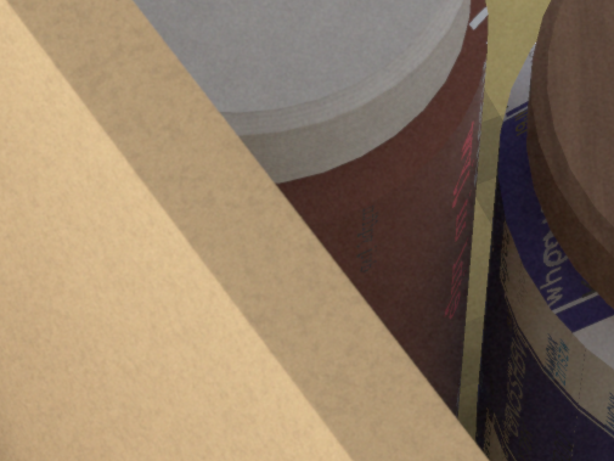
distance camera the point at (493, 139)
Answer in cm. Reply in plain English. Maybe 64.5 cm.
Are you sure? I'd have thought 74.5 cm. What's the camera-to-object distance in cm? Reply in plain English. Around 64.5 cm.
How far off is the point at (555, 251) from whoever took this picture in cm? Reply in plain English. 53.9 cm from the camera.
